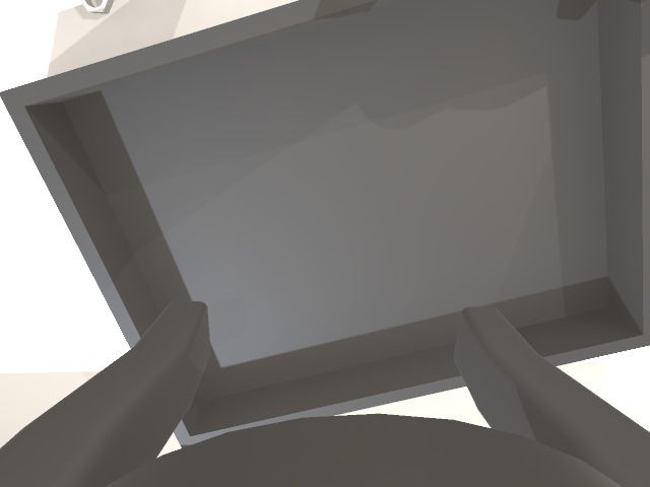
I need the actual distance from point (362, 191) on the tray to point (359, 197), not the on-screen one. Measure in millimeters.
3
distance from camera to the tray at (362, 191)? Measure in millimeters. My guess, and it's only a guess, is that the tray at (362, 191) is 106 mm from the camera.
190
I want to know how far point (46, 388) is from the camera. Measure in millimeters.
230
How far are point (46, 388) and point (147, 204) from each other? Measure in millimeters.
122
